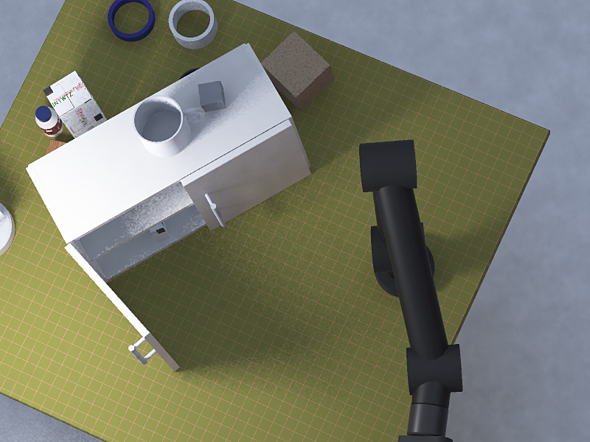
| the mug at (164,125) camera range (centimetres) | 408 |
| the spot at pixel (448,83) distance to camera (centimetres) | 532 |
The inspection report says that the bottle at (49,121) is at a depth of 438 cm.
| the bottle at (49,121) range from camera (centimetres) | 438 |
